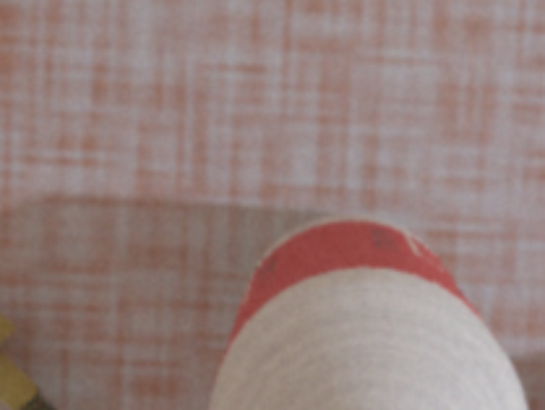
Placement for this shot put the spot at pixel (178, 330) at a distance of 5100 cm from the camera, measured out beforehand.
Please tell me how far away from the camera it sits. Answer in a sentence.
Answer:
About 35 cm, going by the photo. Is 5100 cm a typo?
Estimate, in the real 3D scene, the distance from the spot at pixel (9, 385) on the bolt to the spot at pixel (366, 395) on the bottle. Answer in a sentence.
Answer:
I get 15.8 cm.
